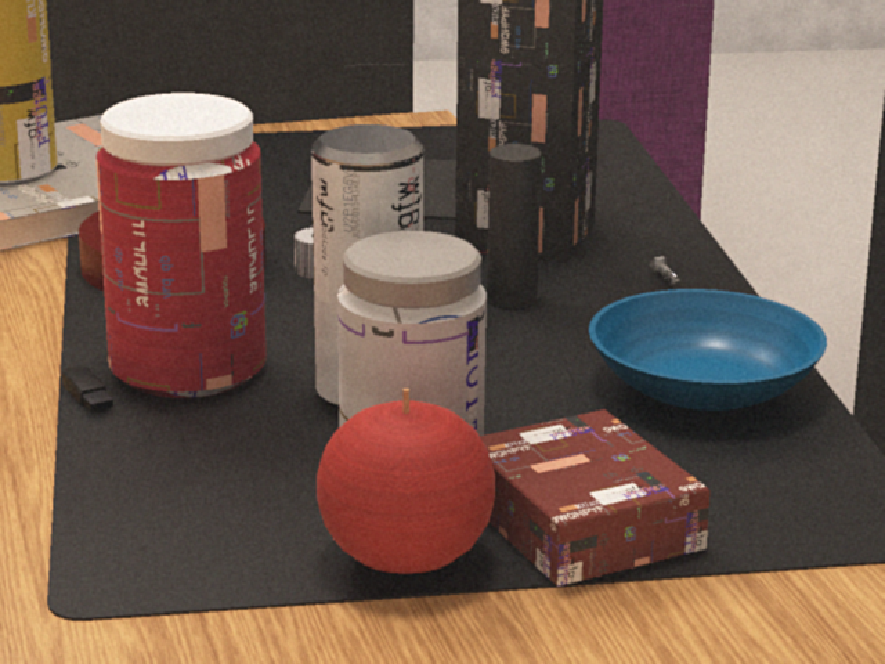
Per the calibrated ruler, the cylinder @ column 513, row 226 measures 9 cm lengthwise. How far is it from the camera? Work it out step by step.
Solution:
Real size: about 9.0 cm (your figure)
Endpoints: (512, 309), (515, 144)
Size in the image = sqrt((515 - 512)^2 + (309 - 144)^2) = 165 px
Focal length: about 2000 px
Distance = focal length * real size / size in the image = 2000 * 9.0 / 165 = 109.1 cm
